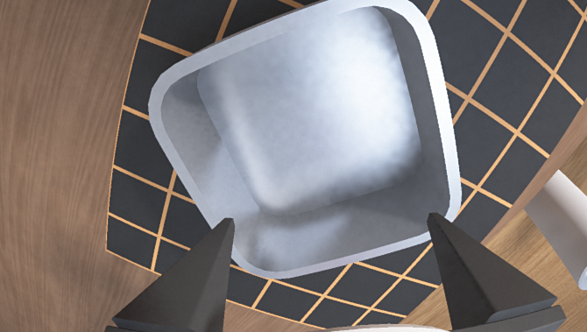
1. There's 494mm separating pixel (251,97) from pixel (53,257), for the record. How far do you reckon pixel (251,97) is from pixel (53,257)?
494mm
